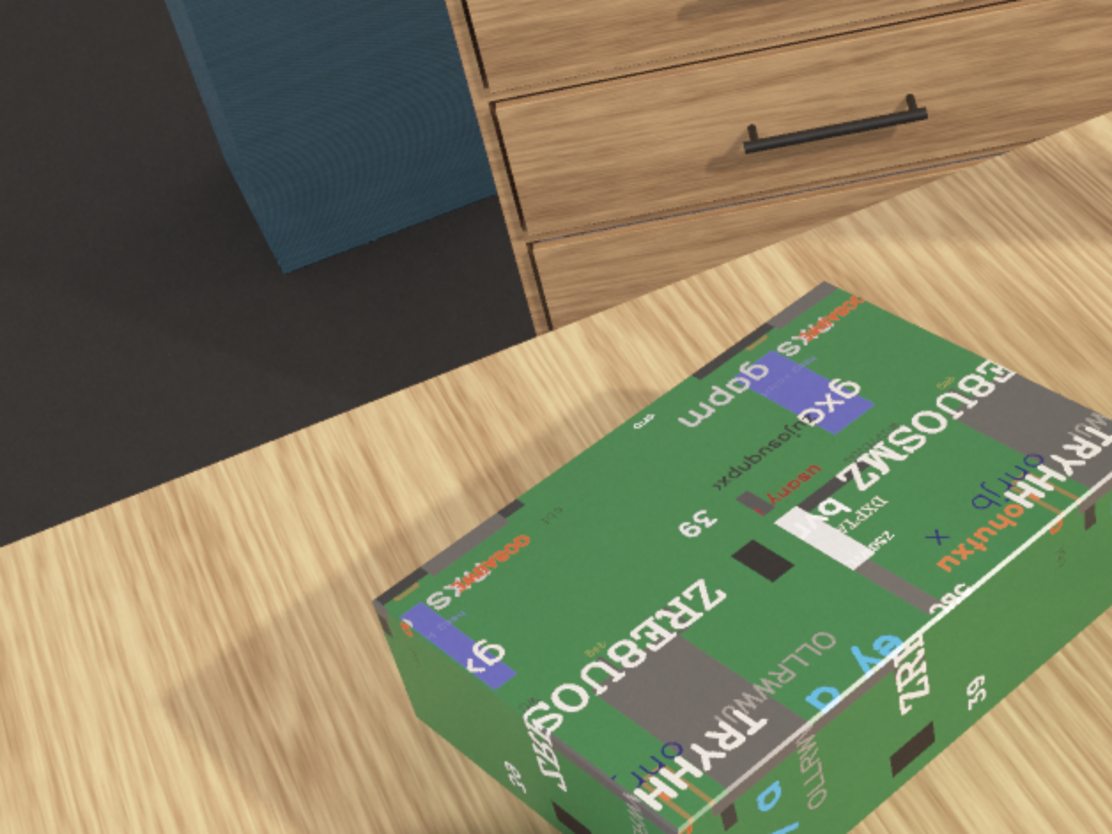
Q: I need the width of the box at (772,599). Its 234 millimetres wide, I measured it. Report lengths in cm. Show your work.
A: Real span ≈ 23.4 cm (your figure)
There's nothing to calculate: the width is 23.4 cm.
